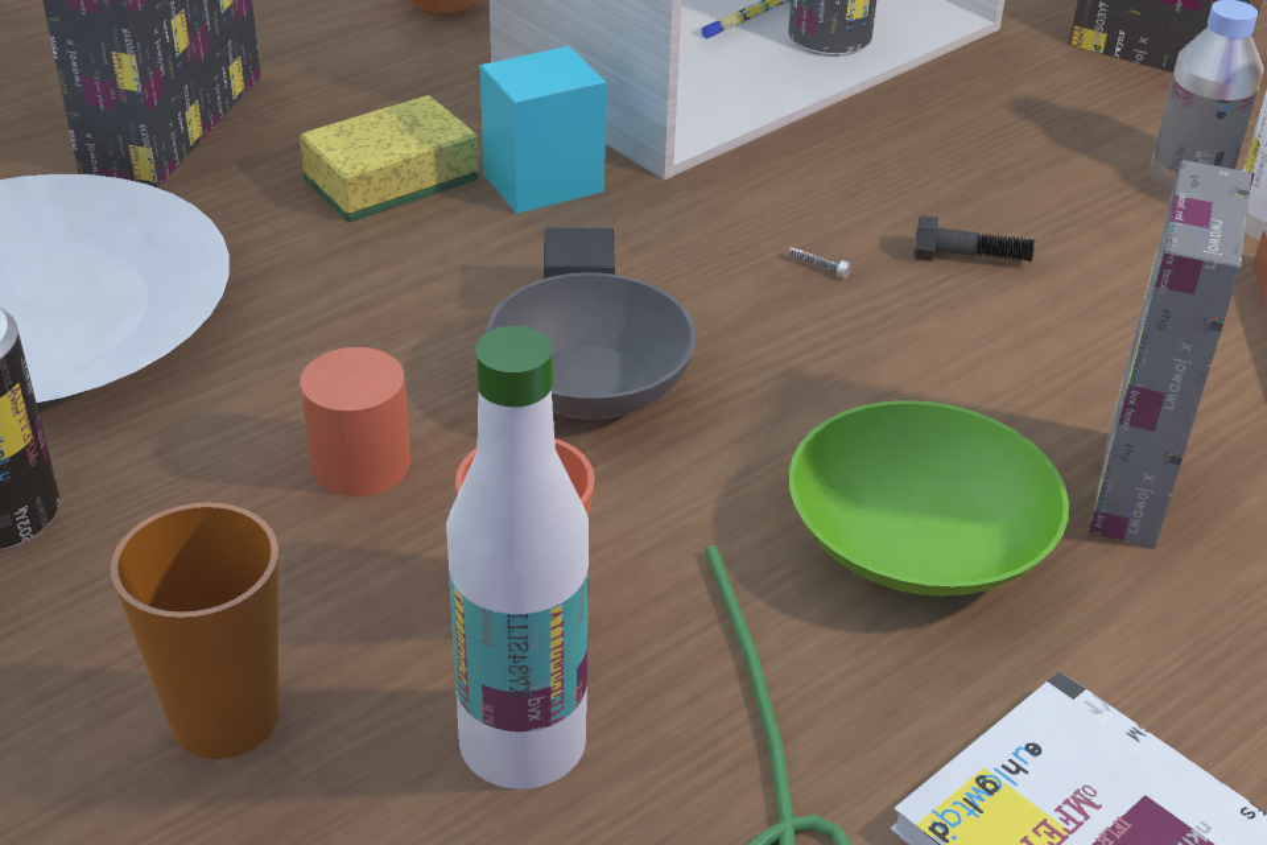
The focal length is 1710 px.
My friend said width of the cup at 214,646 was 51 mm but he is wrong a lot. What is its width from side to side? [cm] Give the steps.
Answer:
Distance from the camera ≈ 75.2 cm
Endpoints: (132, 631), (277, 631)
Span in pixels = 277 − 132 = 145 px
Real span = distance from the camera × span in pixels ÷ focal length = 75.2 × 145 ÷ 1710 = 6.4 cm
